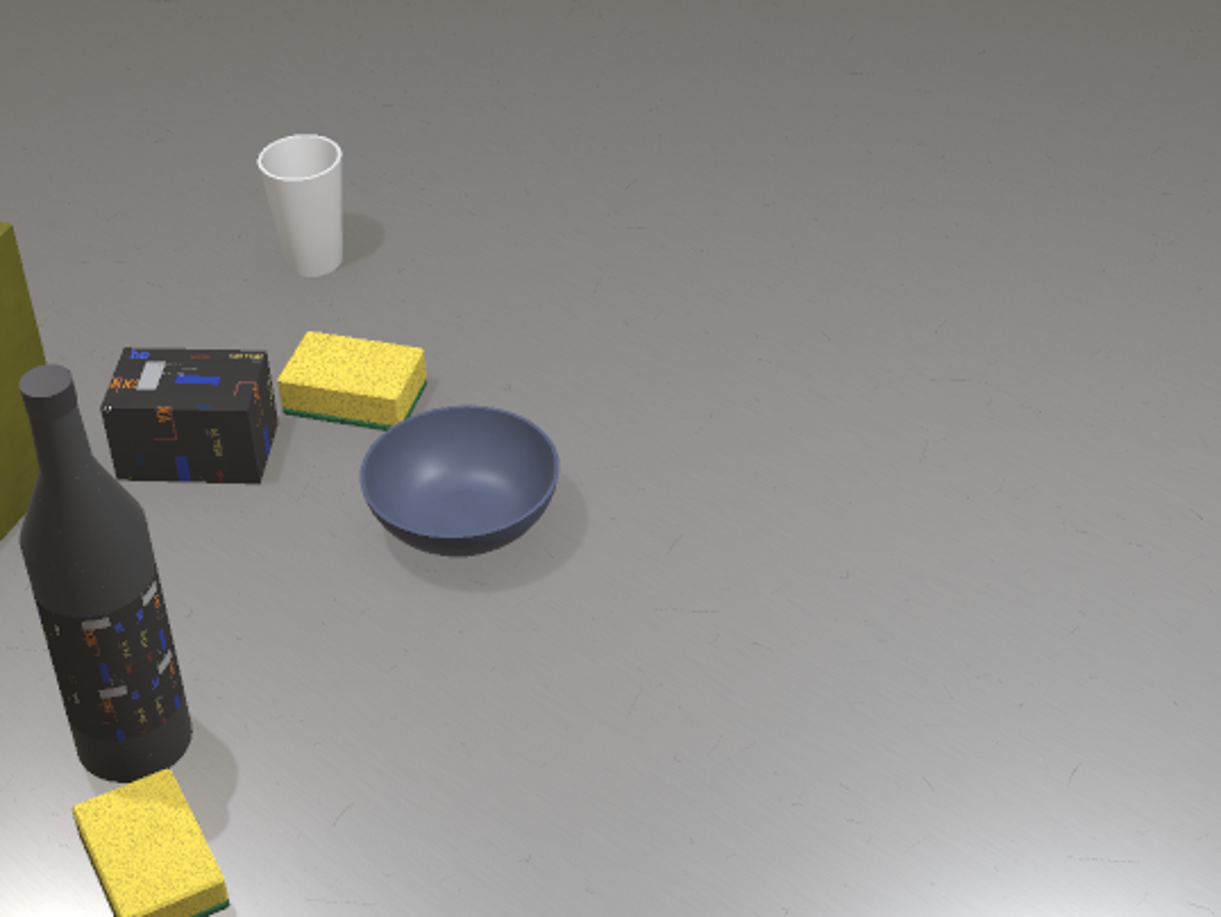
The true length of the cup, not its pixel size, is 11 centimetres.
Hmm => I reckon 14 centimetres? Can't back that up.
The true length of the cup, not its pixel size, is 11 centimetres.
